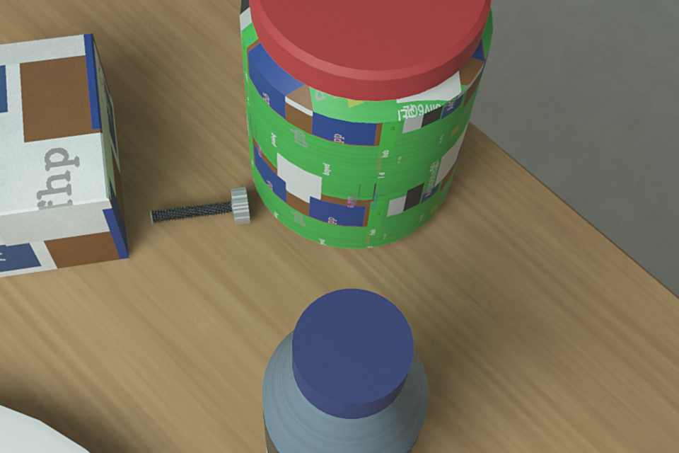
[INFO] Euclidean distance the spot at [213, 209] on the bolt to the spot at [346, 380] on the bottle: 6.4 inches
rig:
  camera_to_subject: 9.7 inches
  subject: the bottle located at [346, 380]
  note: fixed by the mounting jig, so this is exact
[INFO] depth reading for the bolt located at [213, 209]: 15.5 inches
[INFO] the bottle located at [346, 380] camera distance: 9.7 inches
